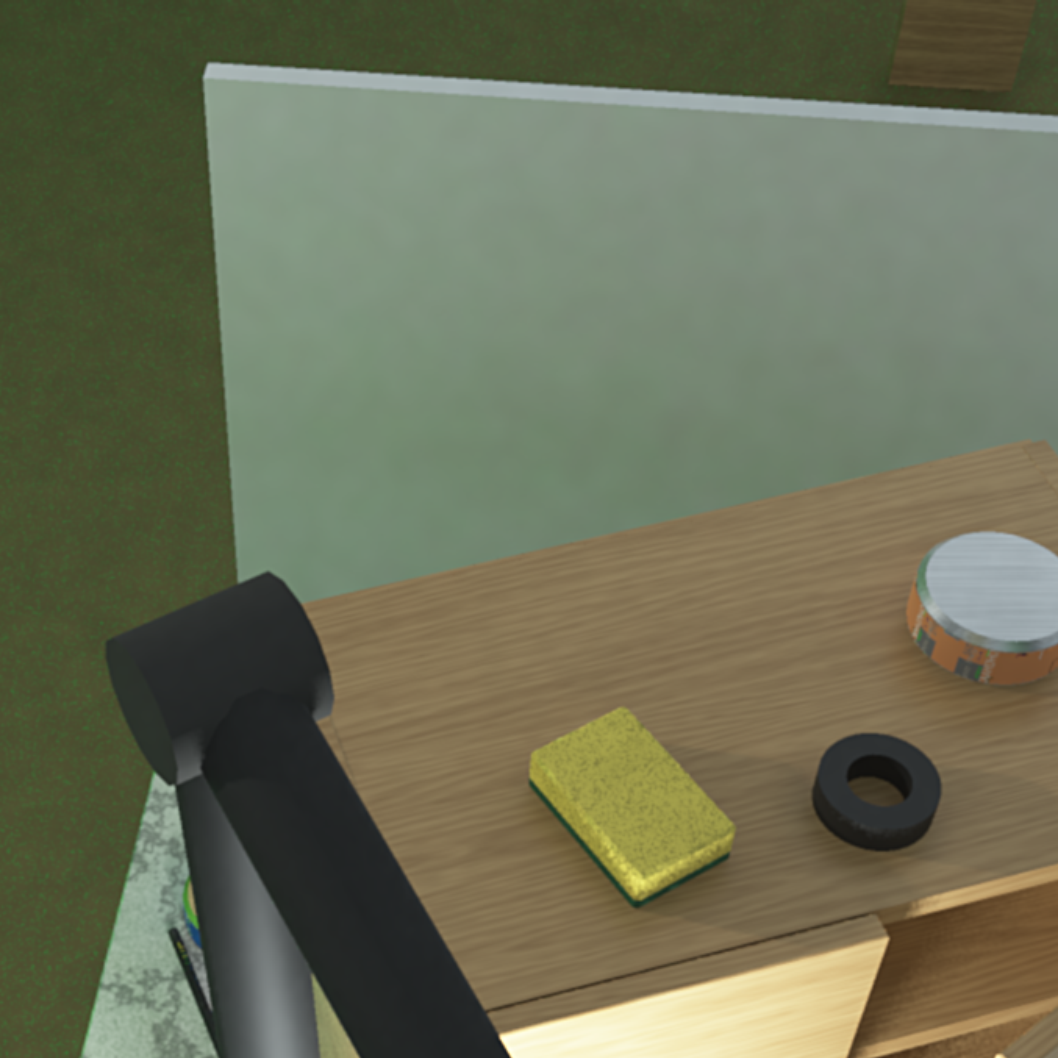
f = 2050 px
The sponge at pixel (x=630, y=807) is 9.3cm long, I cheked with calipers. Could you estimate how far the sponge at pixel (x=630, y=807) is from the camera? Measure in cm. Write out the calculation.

Real span = 9.3 cm (from the question)
Edge pixels: (570, 733), (692, 877)
Span in pixels = sqrt((692 - 570)^2 + (877 - 733)^2) = 189 px
Distance from the camera = focal length * real span / span in pixels = 2050 * 9.3 / 189 = 100.9 cm
